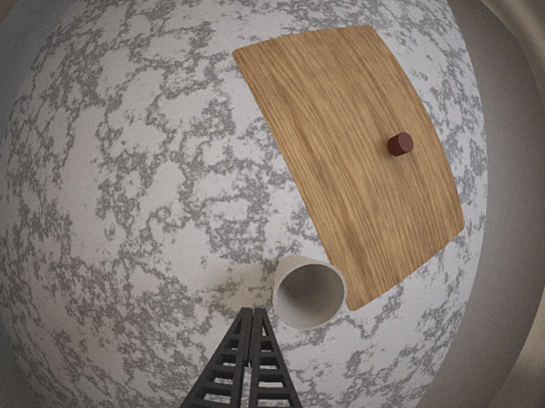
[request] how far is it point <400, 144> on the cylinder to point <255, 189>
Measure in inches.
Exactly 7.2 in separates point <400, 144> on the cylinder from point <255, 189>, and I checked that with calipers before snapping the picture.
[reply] 7.2 in
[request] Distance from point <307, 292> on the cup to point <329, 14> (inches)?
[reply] 16.1 in
